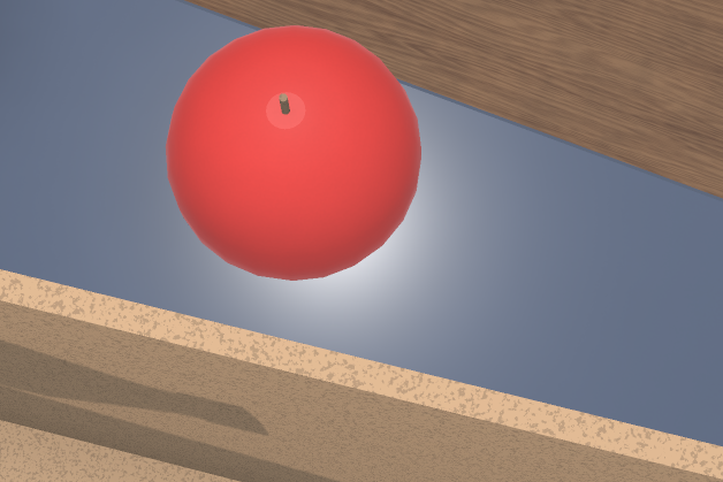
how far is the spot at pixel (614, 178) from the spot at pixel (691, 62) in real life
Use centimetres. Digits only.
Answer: 105.4
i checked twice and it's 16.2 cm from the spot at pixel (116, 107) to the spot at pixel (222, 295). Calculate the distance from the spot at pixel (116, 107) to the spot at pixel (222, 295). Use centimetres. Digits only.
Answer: 16.2
